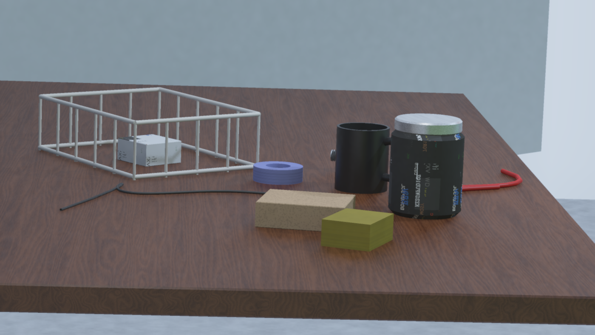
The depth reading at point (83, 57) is 6.6 metres.
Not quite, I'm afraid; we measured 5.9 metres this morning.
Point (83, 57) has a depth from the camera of 5.9 metres.
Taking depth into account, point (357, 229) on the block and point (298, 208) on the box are 0.1 metres apart.
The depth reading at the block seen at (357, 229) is 2.2 metres.
